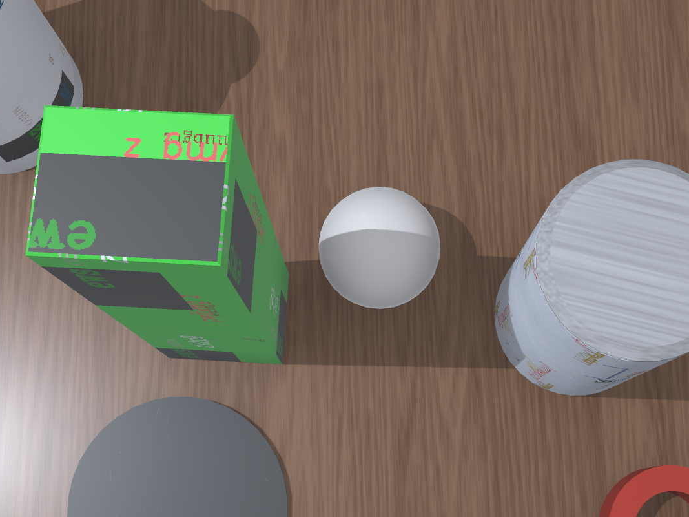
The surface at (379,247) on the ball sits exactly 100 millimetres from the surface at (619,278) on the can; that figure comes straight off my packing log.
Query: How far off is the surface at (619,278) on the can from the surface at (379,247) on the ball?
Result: 100 millimetres
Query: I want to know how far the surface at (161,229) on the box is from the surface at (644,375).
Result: ~242 millimetres
